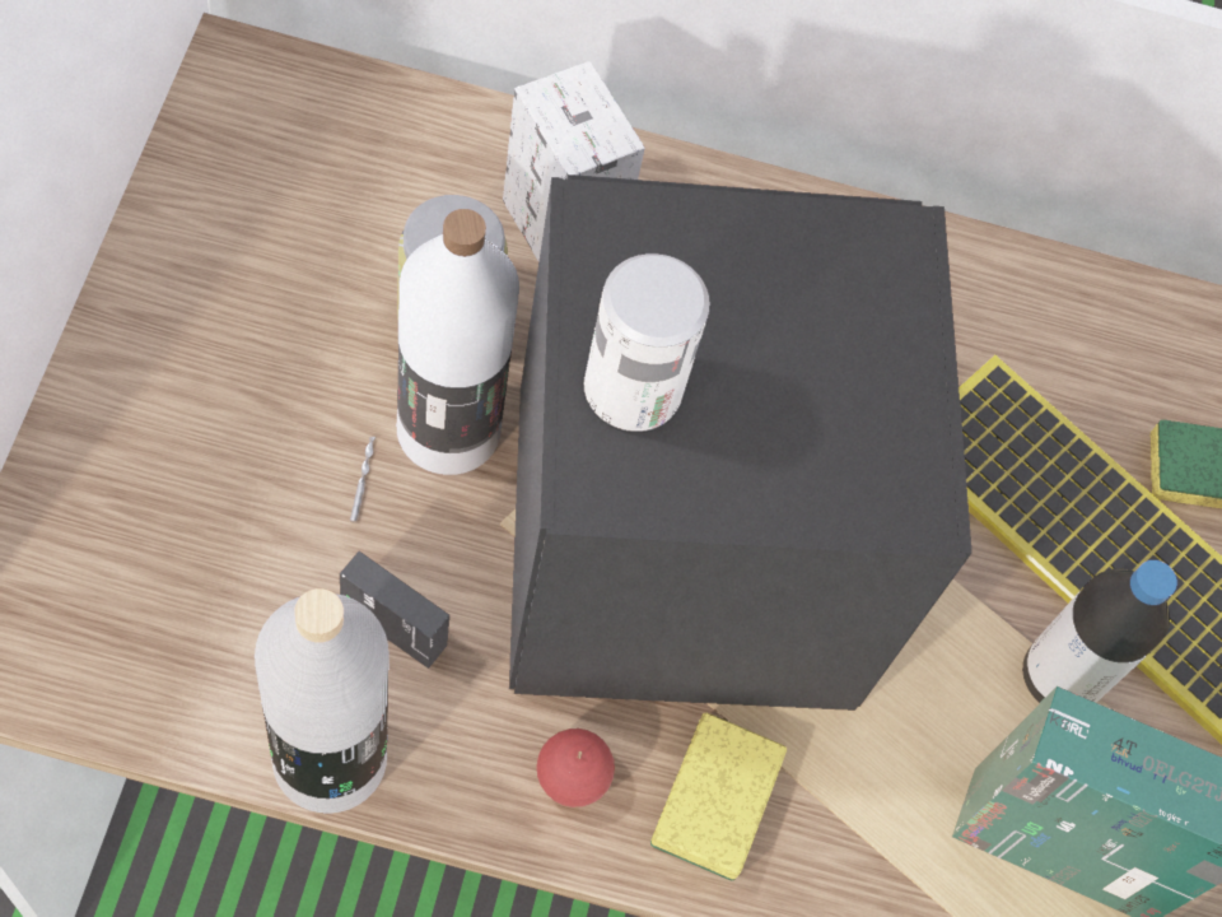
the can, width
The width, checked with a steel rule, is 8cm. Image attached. 8cm.
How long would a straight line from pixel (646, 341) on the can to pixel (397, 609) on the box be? 50.4cm.
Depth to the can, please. 143.3cm.
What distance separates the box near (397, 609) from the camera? 181.2cm.
